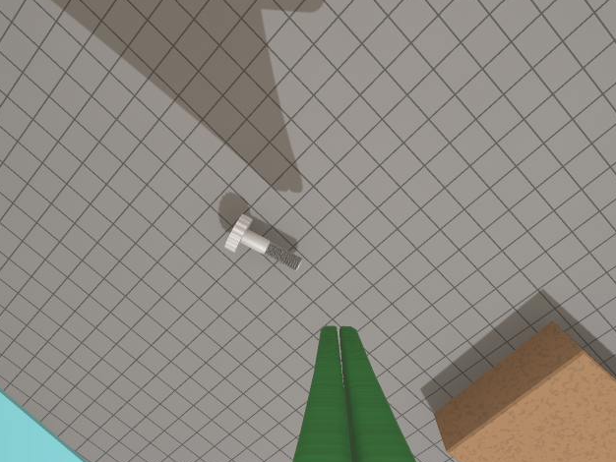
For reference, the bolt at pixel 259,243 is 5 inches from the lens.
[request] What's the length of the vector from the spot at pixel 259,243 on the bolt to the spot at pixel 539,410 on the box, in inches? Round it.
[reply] 4 inches
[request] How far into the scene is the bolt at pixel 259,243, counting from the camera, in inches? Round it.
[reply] 5 inches
